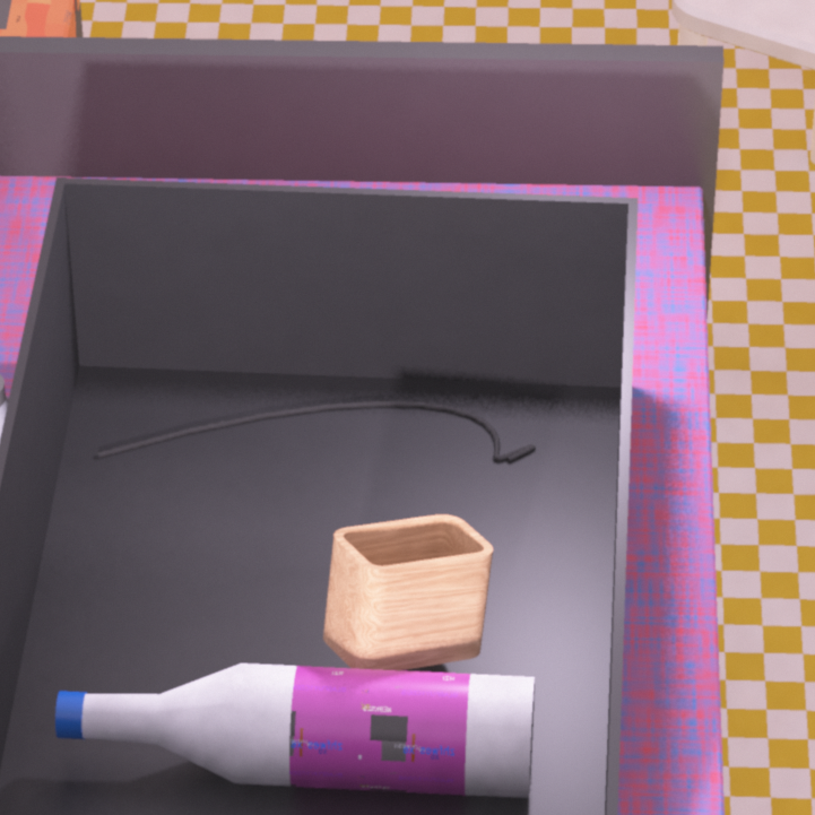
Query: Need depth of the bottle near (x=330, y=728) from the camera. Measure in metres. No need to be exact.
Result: About 2.4 m.
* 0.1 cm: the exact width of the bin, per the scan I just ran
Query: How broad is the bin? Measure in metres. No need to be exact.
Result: About 0.1 m, going by the photo. Is 0.1 cm a typo?
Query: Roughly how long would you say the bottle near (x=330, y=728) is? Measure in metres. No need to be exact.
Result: About 0.3 m.
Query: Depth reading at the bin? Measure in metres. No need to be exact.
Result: About 2.4 m.
